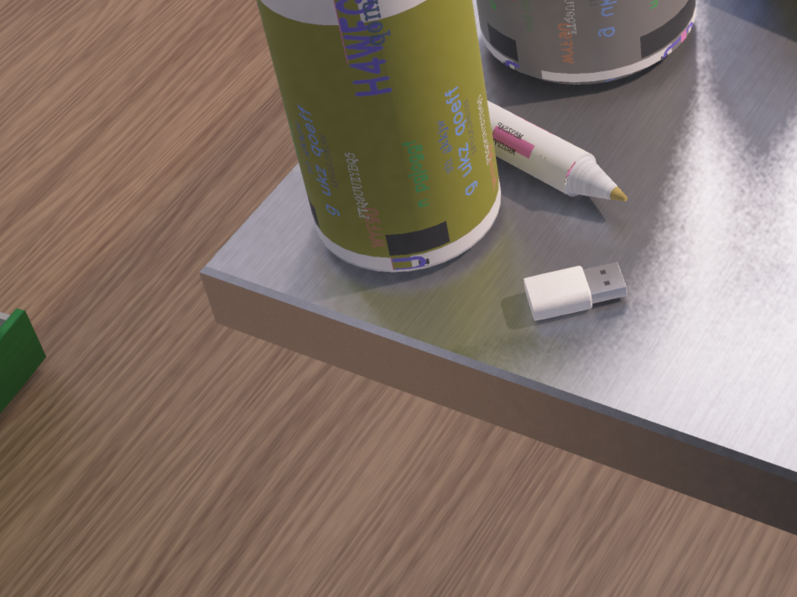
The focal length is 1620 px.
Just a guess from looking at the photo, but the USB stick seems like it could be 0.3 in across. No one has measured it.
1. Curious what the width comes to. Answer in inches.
about 0.6 in
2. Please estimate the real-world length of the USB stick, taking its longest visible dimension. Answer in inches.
about 1.2 in
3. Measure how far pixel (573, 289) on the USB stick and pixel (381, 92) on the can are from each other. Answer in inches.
about 3.6 in
